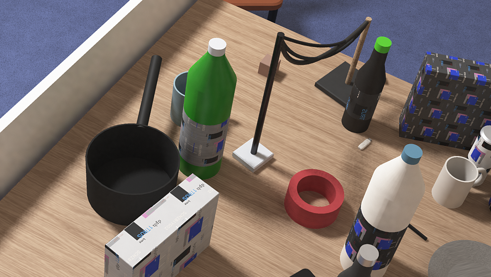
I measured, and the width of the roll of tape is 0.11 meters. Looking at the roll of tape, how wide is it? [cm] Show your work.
Physical span = 11.0 cm (from the question)
So the width is 11.0 cm.
